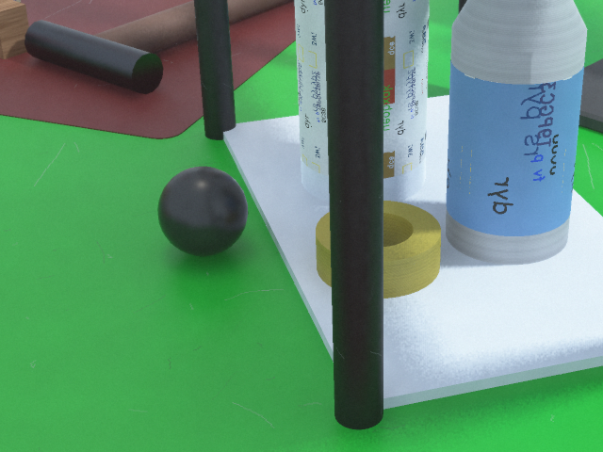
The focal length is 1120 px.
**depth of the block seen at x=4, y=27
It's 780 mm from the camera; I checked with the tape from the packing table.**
780 mm.

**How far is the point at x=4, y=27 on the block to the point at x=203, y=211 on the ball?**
~337 mm.

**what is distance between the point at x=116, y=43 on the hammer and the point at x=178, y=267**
~249 mm.

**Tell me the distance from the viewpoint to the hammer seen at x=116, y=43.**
~731 mm.

